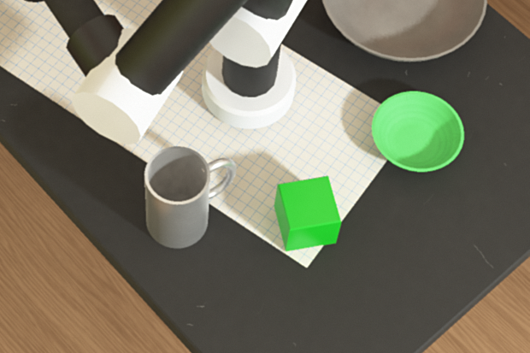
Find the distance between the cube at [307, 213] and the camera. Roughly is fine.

1.3 metres, roughly.

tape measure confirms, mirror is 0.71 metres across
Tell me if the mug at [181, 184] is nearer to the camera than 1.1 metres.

no

